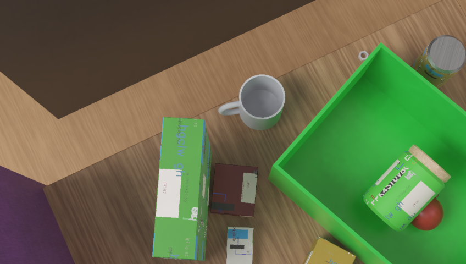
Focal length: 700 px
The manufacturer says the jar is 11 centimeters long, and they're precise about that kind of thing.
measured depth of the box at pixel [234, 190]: 108 centimeters.
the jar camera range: 99 centimeters.
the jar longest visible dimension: 11 centimeters.
